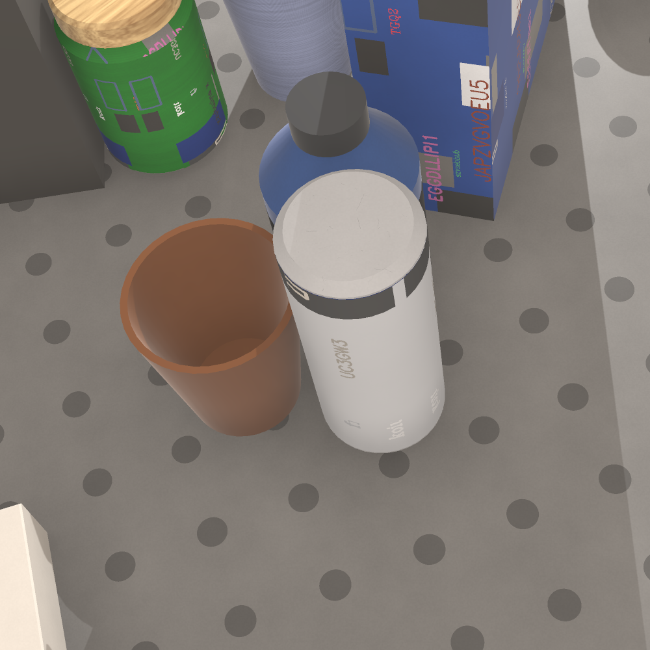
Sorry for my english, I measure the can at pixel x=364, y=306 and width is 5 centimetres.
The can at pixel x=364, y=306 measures 5 centimetres across.
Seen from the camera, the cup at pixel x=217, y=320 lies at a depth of 54.2 centimetres.
